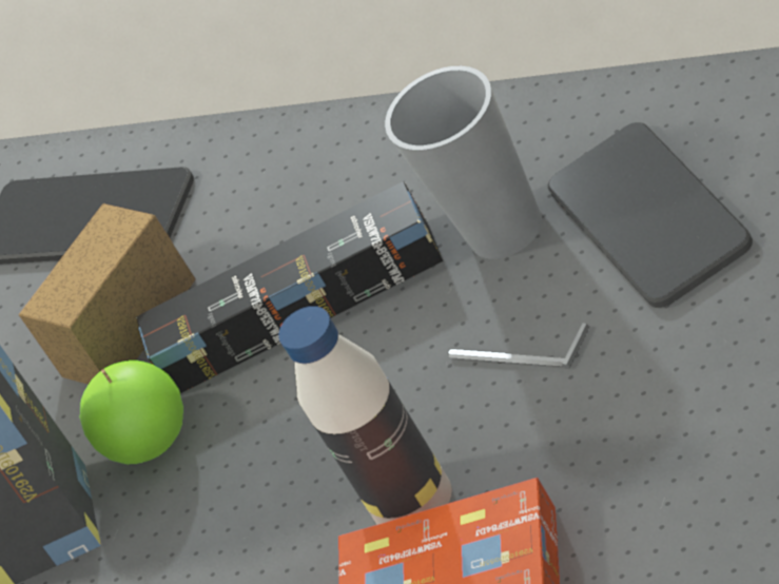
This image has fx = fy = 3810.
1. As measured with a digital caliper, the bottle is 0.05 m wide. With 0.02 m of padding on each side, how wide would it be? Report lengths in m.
0.09 m
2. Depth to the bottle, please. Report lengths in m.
2.19 m
